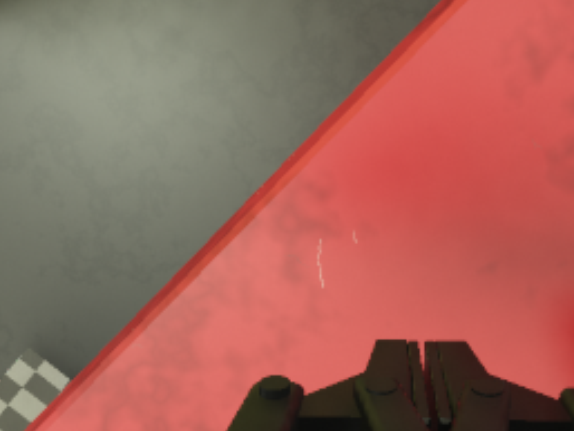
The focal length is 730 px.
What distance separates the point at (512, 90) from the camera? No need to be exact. About 18cm.
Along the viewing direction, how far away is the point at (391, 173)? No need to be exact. About 19cm.
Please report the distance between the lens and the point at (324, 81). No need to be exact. About 78cm.
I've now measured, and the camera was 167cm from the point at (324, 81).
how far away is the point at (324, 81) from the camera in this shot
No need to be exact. 167cm.
